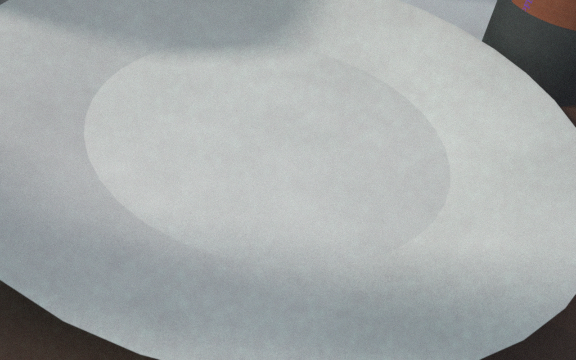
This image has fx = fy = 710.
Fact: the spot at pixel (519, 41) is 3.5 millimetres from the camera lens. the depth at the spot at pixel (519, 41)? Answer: It looks closer to 333 millimetres, so I'd double-check that 3.5 millimetres.
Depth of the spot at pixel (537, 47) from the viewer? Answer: 328 millimetres.
